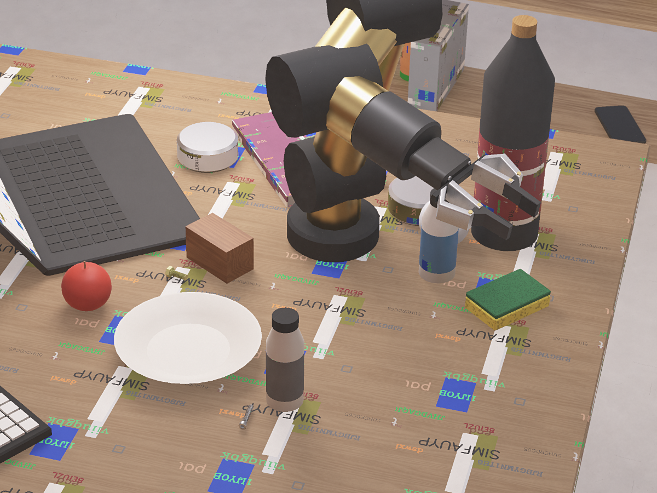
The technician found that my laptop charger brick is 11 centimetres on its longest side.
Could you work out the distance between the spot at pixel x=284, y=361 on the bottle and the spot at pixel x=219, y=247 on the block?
Somewhere around 27 centimetres.
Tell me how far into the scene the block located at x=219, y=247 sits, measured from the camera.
The block located at x=219, y=247 sits about 210 centimetres away.
